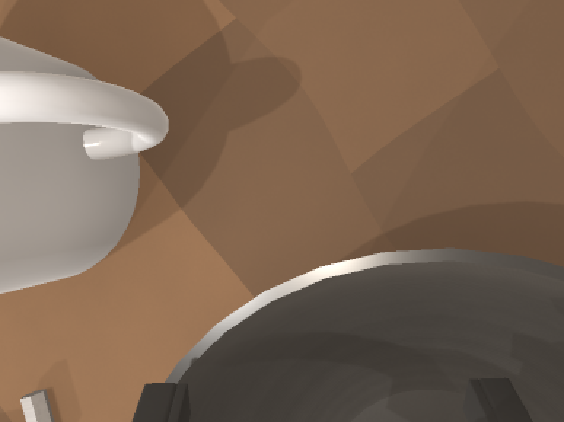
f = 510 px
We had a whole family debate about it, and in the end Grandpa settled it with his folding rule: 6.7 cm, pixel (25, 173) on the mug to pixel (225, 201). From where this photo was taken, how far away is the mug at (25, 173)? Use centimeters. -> about 13.9 cm
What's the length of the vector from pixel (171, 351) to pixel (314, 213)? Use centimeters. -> about 7.6 cm
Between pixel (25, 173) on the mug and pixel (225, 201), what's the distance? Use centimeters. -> 6.7 cm
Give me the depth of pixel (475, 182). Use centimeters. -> about 16.3 cm
